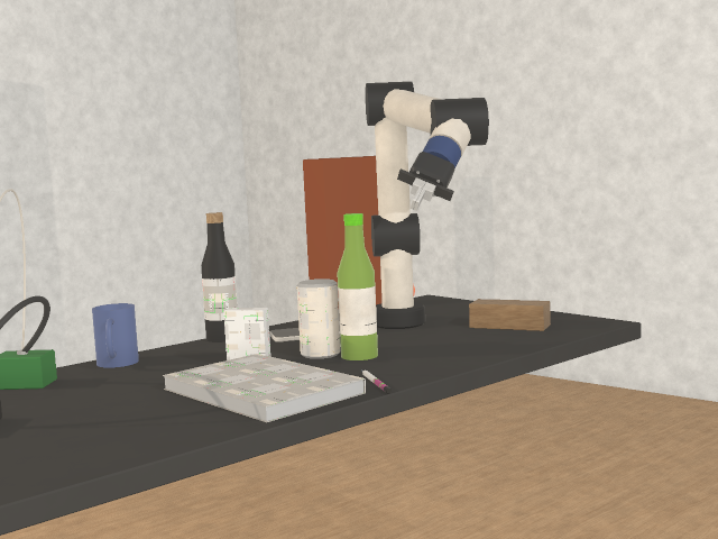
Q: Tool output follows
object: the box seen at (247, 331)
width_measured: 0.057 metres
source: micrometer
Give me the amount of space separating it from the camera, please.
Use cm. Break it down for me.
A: Actual span = 5.7 cm, as given
Edge pixels: (226, 334), (268, 331)
Apparent span = √((268 - 226)² + (334 - 331)²) = 42 px
Focal length ≈ 880 px
Distance = focal length · actual span / apparent span = 880 · 5.7 / 42 = 119.4 cm
